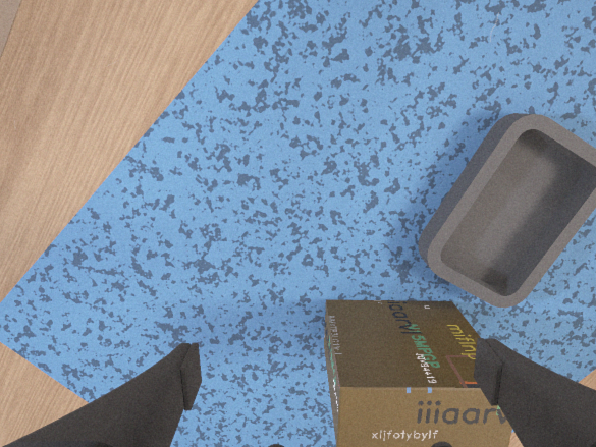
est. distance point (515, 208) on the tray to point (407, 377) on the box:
13.2 cm.
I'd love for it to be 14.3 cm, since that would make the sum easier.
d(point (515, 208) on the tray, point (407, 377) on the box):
13.2 cm.
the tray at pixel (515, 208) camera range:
26.6 cm.
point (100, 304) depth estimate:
28.4 cm.
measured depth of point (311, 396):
30.5 cm.
